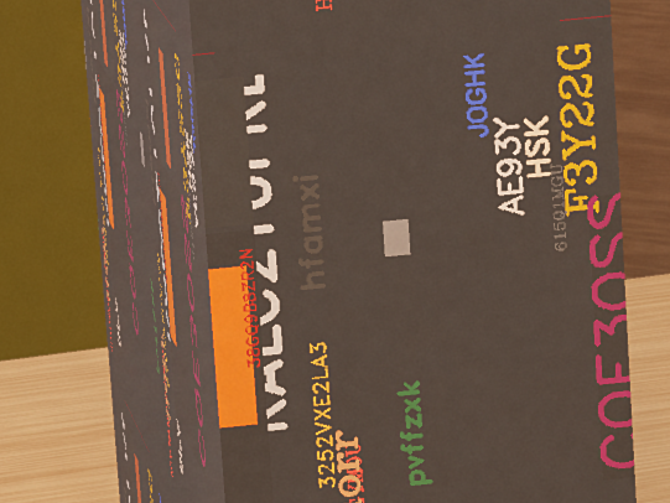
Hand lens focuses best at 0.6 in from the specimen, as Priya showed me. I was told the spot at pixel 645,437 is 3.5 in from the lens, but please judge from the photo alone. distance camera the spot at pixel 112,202 32.3 in.
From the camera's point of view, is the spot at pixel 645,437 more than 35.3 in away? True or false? True.
